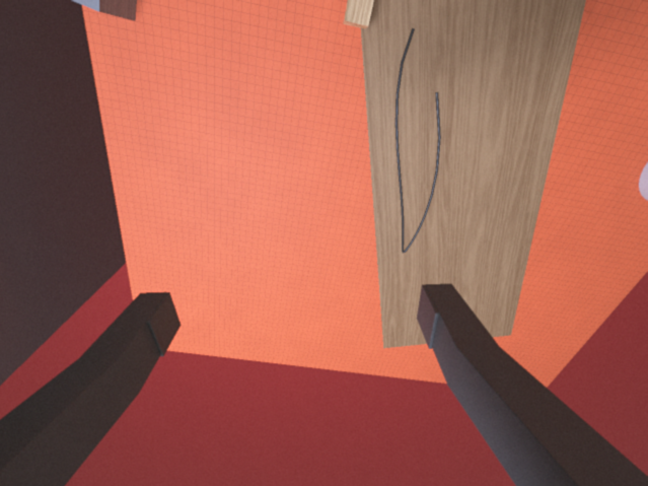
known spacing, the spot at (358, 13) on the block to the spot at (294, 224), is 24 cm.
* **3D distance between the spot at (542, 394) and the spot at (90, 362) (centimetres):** 10.9
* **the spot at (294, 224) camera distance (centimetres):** 41.2
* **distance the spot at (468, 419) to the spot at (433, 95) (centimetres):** 267.7
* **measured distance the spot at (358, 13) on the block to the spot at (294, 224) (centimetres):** 24
